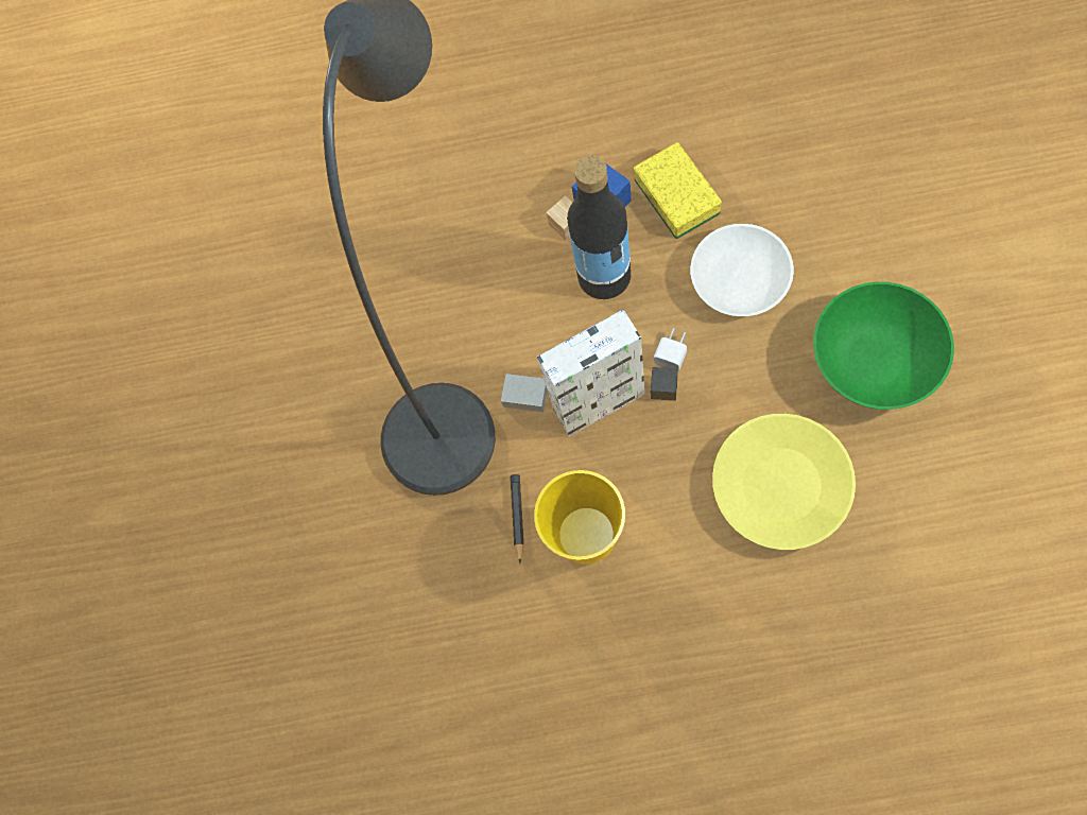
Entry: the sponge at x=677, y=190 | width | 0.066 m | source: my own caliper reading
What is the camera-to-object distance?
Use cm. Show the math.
Actual size = 6.6 cm (as stated)
Edge pixels: (653, 207), (700, 173)
Apparent size = √((700 - 653)² + (207 - 173)²) = 58 px
Focal length ≈ 1120 px
Depth = focal length · actual size / apparent size = 1120 · 6.6 / 58 = 127.4 cm
